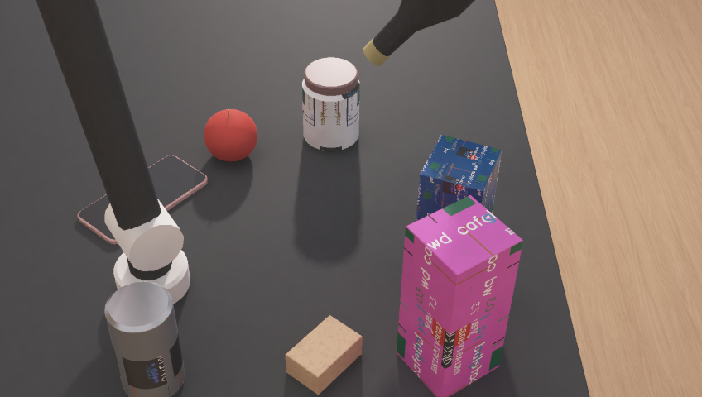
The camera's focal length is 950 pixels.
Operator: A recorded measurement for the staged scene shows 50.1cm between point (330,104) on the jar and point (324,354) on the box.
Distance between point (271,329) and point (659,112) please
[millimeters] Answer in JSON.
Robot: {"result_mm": 2721}
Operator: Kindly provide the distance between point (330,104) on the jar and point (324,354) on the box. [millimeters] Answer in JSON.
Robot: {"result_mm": 501}
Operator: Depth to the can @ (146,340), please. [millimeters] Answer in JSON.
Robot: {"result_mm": 1237}
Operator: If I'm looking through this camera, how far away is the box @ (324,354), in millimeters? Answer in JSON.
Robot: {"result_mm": 1348}
